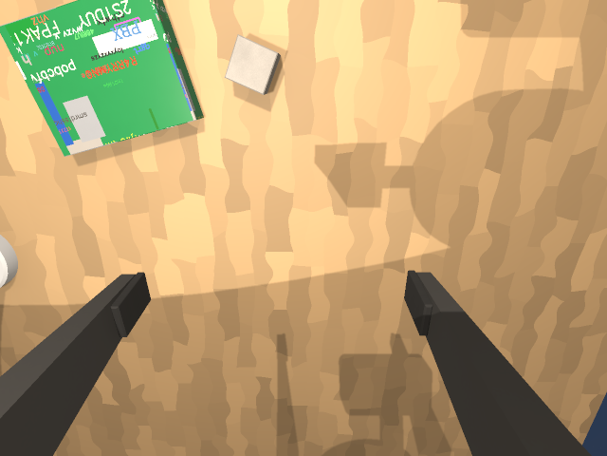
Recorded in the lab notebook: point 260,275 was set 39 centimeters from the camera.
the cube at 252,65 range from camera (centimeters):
27.8
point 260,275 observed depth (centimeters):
39
